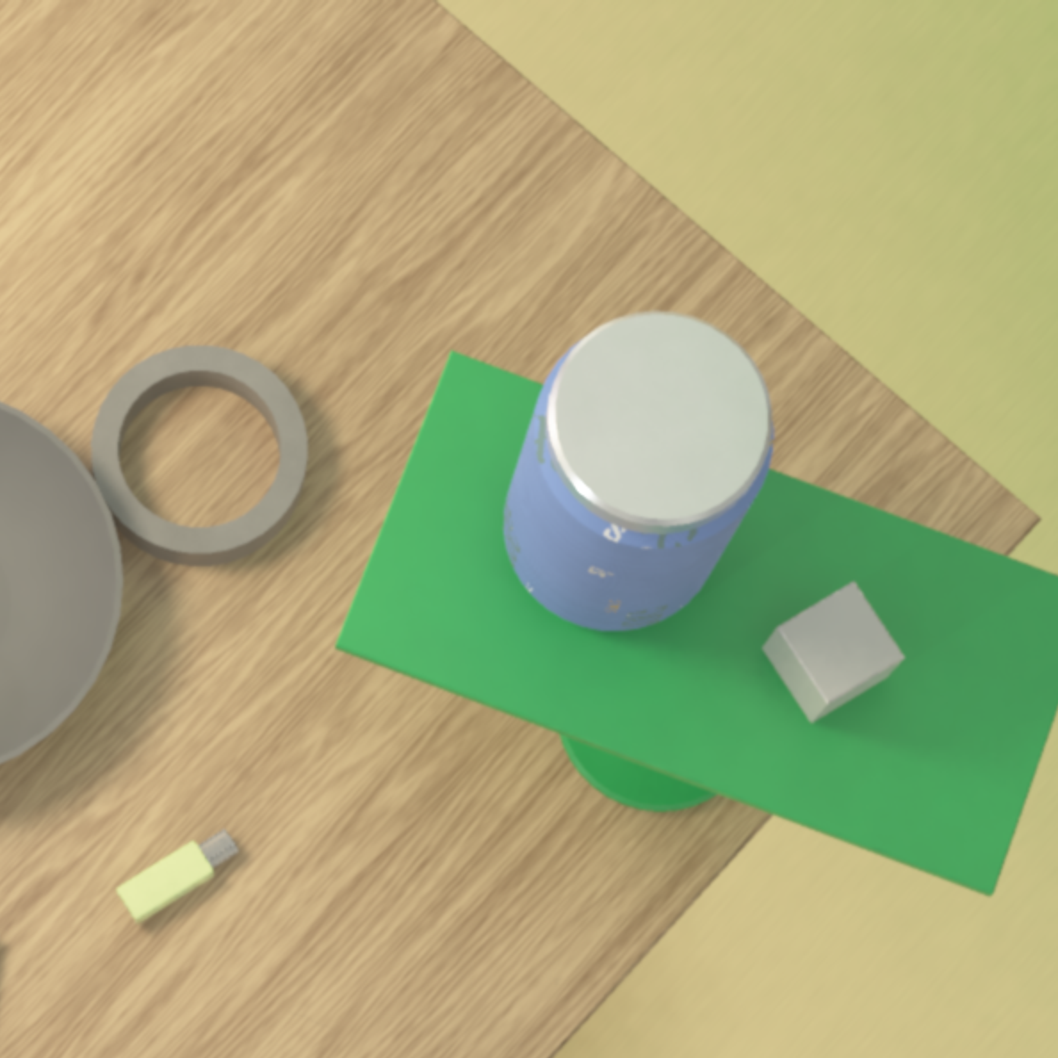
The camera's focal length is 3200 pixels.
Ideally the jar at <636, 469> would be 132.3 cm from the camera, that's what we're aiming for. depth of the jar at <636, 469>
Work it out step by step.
Actual span ≈ 8.6 cm
Opposite edges: (534, 410), (735, 529)
Span in pixels = √((735 - 534)² + (529 - 410)²) = 234 px
Depth = focal length · actual span / span in pixels = 3200 · 8.6 / 234 = 117.6 cm
